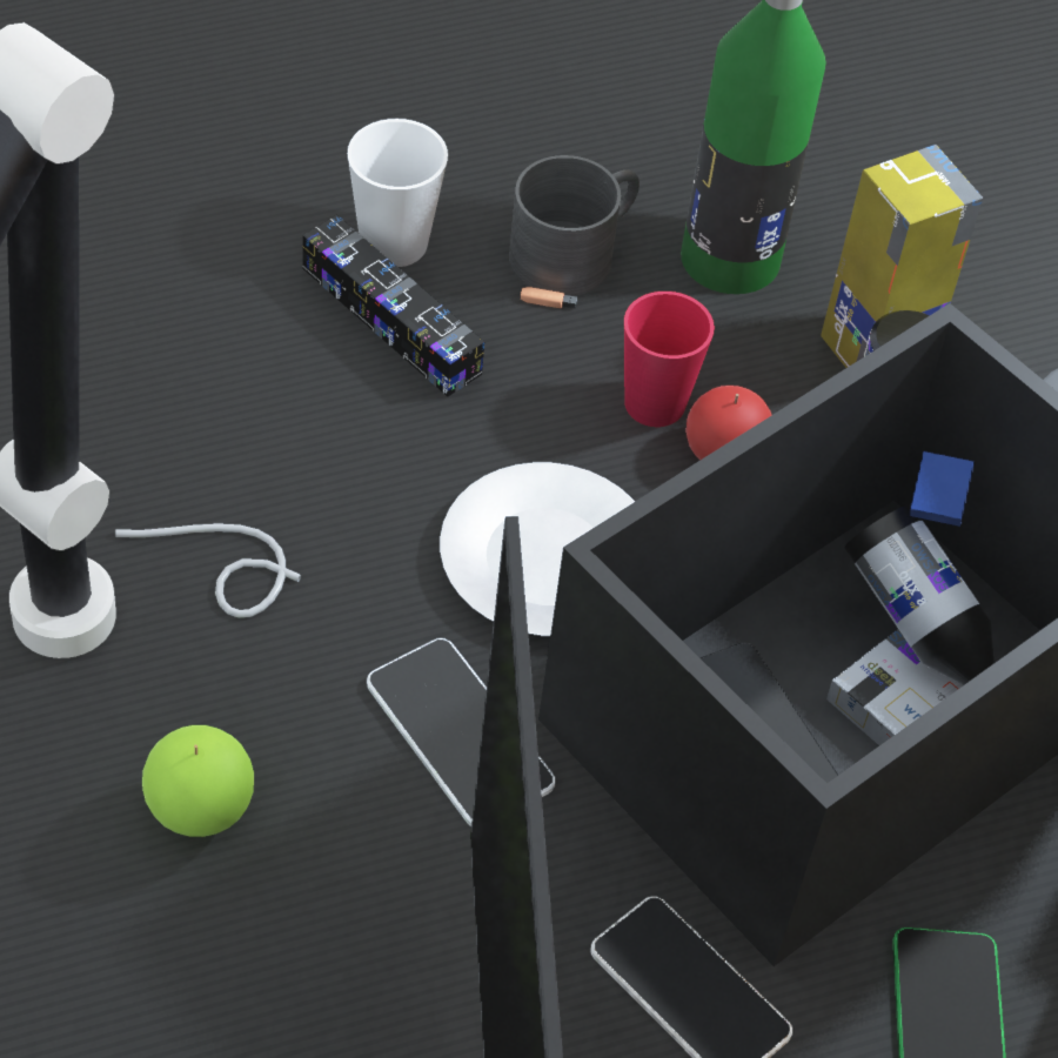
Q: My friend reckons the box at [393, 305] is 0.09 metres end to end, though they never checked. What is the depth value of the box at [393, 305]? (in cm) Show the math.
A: True size ≈ 19.8 cm
Edges: (309, 231), (476, 378)
Size in pixels = √((476 - 309)² + (378 - 231)²) = 222 px
Focal length ≈ 2440 px
Depth = focal length · true size / size in pixels = 2440 · 19.8 / 222 = 217.6 cm
